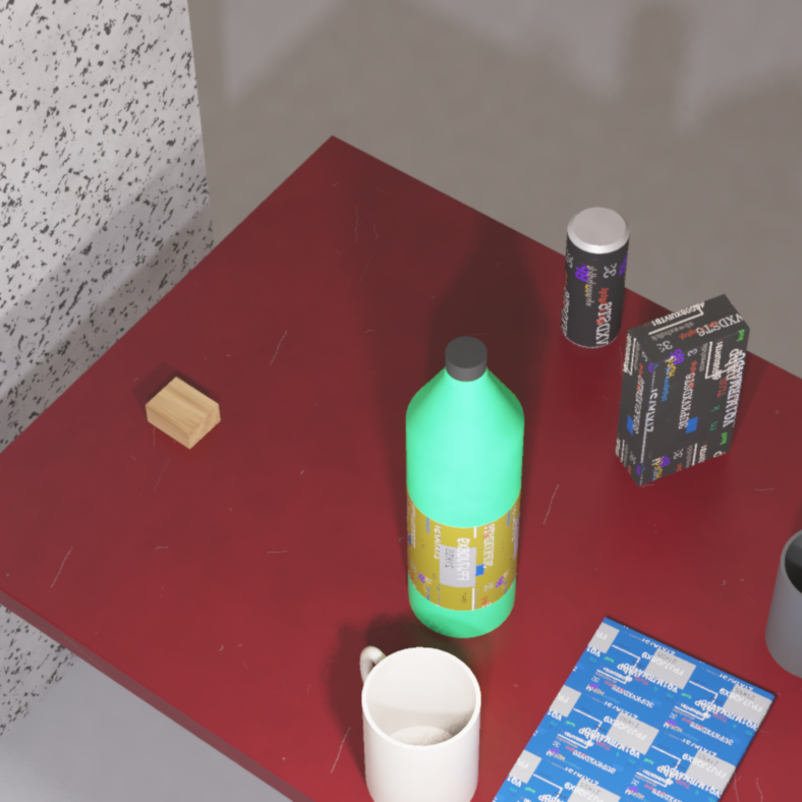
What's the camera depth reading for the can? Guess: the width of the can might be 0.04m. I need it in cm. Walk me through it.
Real span ≈ 5.1 cm
Edges: (564, 275), (624, 279)
Span in the image = √((624 − 564)² + (279 − 275)²) = 60 px
Focal length ≈ 2300 px
Depth = focal length × real span / span in the image = 2300 × 5.1 / 60 = 195.5 cm
